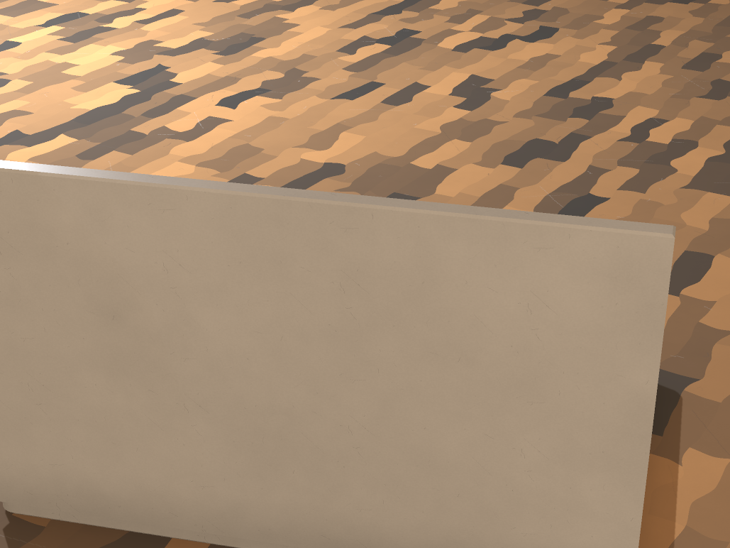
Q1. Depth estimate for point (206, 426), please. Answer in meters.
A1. Around 0.58 m.

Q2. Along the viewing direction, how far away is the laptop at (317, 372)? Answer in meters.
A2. It's 0.547 m away.

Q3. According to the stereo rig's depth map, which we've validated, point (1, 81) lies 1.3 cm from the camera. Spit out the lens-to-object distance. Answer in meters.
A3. It looks closer to 1.274 m, so I'd double-check that 1.3 cm.

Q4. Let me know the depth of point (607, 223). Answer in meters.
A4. I'd estimate 0.478 m.

